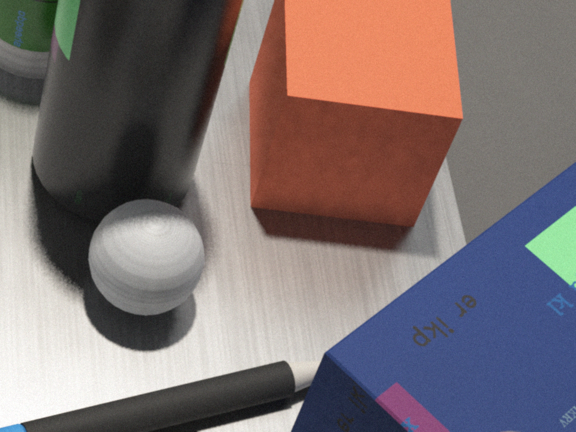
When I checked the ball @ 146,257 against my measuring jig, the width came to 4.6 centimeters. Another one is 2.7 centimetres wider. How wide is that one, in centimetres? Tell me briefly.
It works out to 7.3 centimetres.

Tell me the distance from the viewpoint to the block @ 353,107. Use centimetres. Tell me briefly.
It's 73.1 centimetres away.

